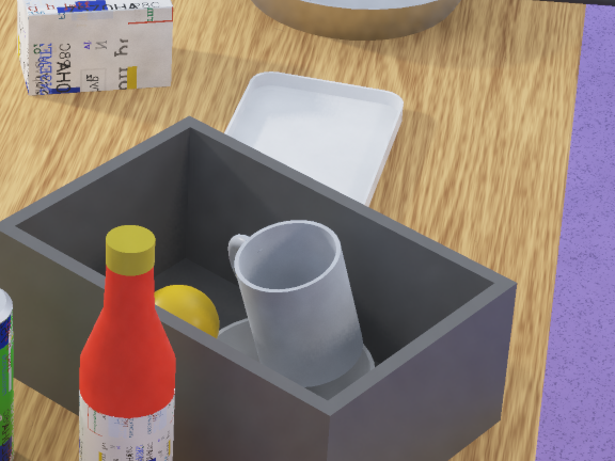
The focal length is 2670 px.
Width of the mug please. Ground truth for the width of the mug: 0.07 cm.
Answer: It looks closer to 0.07 m, so I'd double-check that 0.07 cm.
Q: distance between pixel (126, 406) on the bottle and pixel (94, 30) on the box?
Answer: 0.58 m
